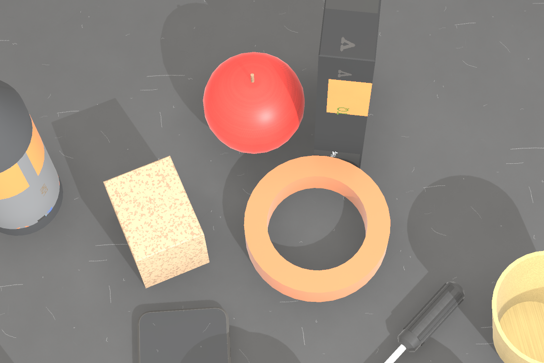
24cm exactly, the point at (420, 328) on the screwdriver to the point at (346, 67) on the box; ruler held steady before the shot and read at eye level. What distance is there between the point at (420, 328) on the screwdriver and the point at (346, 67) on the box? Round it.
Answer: 24cm
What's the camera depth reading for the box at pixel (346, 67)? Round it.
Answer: approx. 87cm
